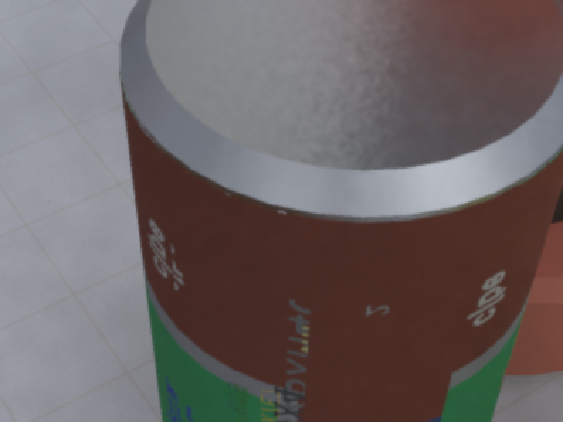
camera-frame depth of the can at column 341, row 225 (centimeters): 13.5
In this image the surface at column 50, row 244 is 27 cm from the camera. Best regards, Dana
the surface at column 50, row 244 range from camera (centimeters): 27
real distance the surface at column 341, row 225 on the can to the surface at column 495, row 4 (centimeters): 4.1
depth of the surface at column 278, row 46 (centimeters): 14.1
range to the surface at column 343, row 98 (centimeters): 13.5
